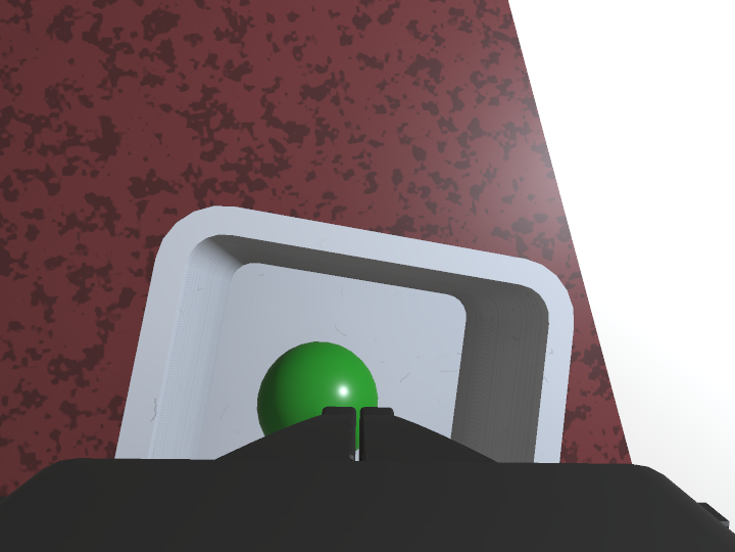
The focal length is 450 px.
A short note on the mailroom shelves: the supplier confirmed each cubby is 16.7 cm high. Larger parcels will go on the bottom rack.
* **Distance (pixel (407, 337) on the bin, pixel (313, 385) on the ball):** 5.4 cm.
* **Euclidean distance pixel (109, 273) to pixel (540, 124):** 18.5 cm.
